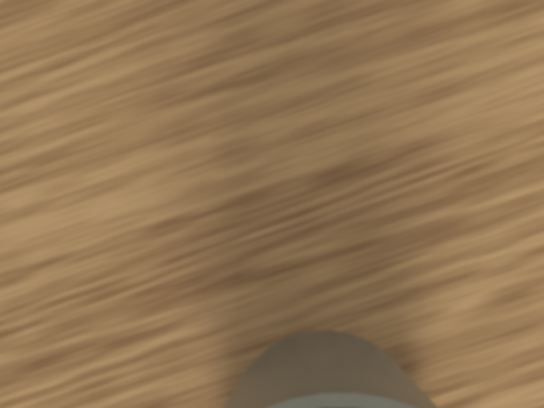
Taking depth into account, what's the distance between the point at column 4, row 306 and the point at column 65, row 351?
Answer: approx. 2 centimeters
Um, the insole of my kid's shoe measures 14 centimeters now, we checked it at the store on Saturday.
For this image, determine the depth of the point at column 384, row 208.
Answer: approx. 32.2 centimeters
